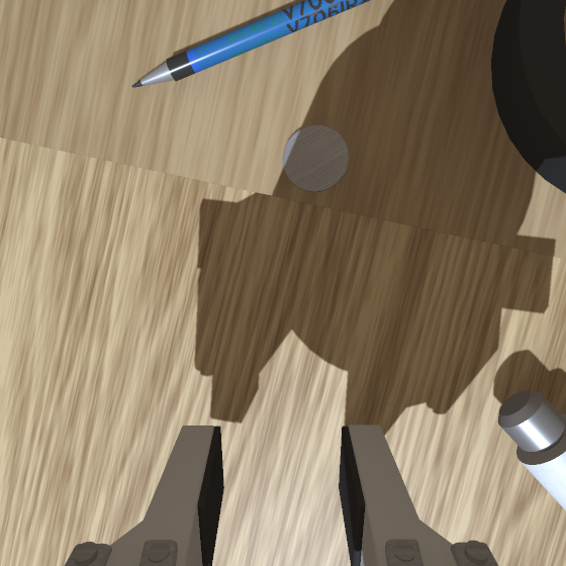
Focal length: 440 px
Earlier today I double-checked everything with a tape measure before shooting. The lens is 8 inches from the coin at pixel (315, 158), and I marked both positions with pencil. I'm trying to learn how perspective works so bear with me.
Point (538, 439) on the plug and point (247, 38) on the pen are 8 inches apart.
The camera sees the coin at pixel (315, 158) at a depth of 8 inches.
